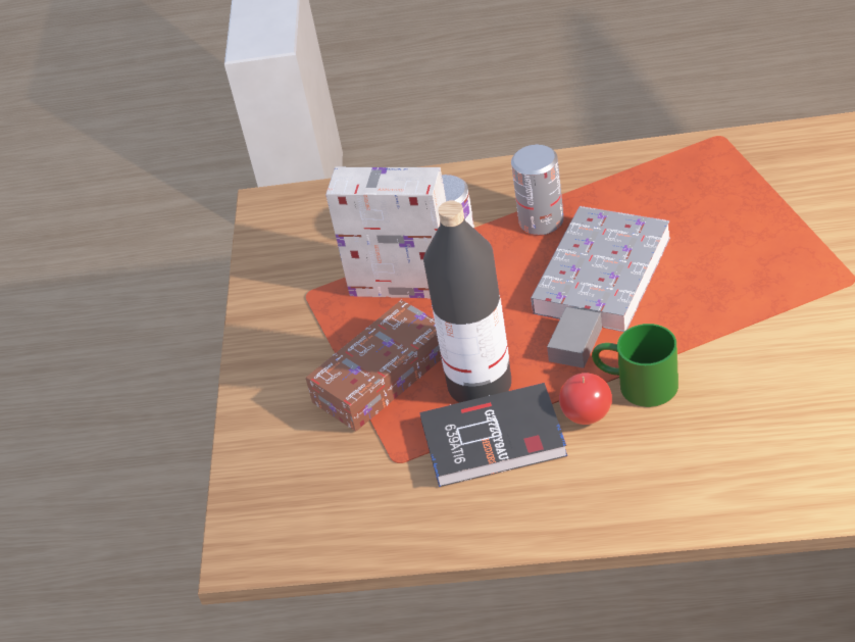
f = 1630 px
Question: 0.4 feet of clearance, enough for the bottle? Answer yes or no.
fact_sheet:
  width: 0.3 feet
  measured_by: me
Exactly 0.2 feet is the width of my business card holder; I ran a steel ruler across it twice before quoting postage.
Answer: Yes.

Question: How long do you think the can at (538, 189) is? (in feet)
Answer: 0.5 feet.

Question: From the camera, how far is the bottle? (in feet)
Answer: The depth is 7.2 feet.

